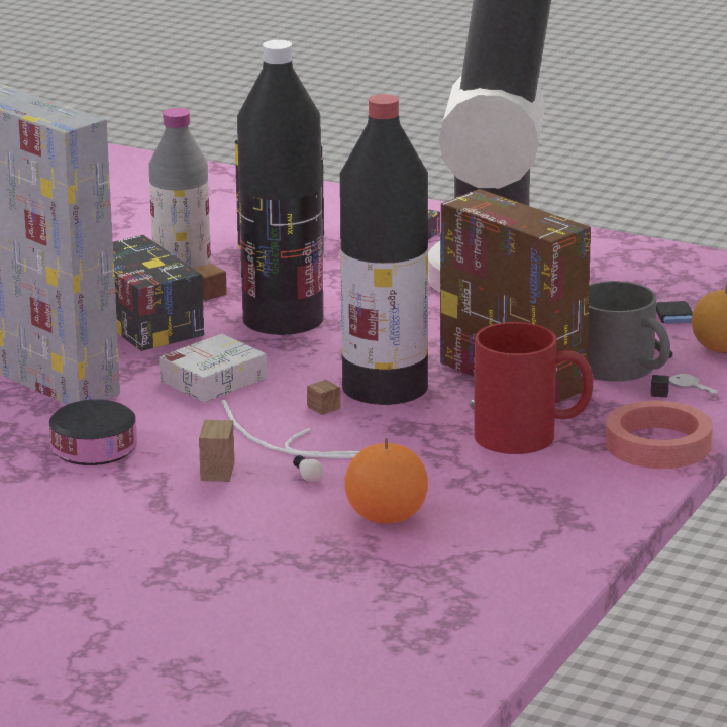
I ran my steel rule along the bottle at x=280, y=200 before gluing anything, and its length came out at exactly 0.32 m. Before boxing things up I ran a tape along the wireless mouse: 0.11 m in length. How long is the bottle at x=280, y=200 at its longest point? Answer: 0.32 m
